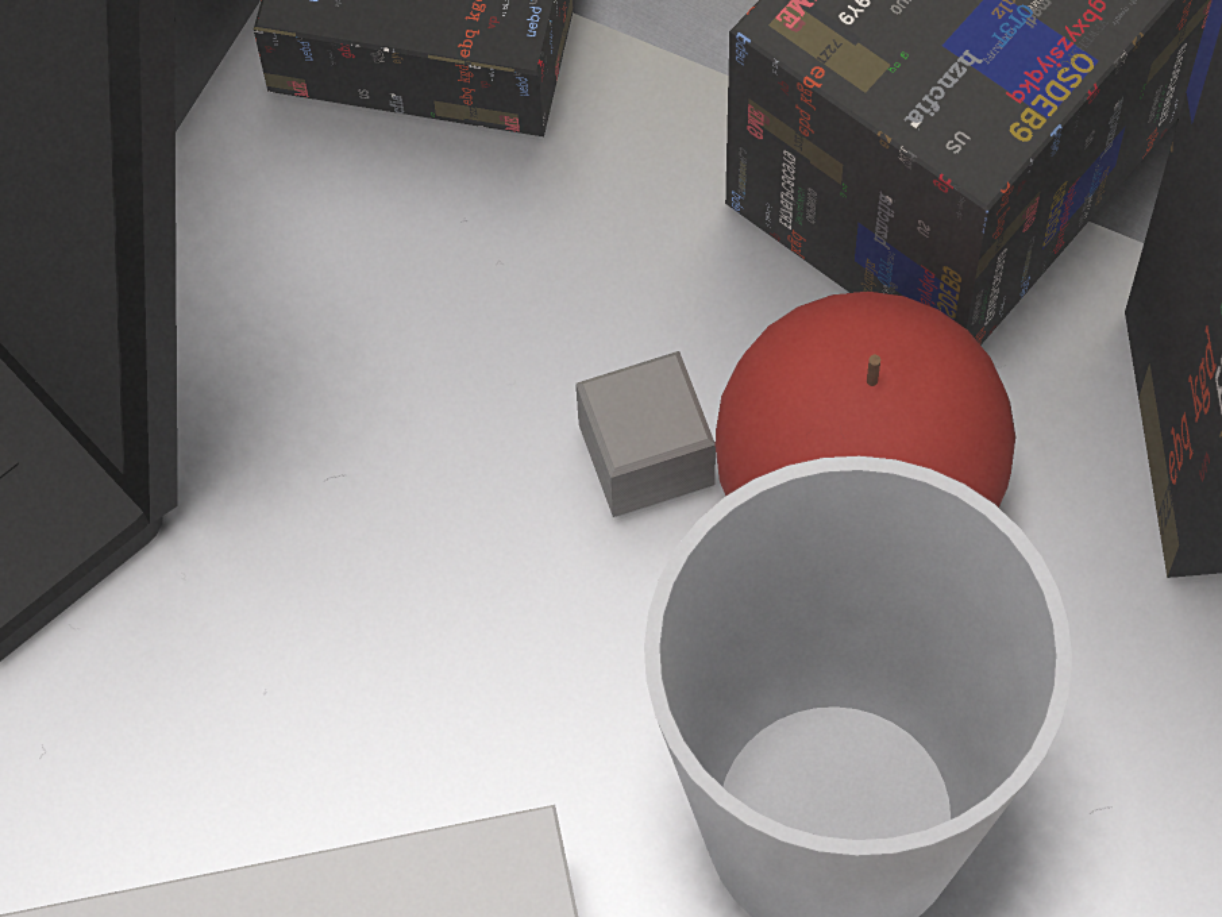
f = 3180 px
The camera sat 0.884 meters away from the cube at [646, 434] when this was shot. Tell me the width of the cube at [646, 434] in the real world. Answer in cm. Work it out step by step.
Depth ≈ 88.4 cm, as given
Endpoints: (589, 452), (703, 415)
Size in pixels = sqrt((703 - 589)^2 + (452 - 415)^2) = 120 px
Actual size = depth * size in pixels / focal length = 88.4 * 120 / 3180 = 3.3 cm
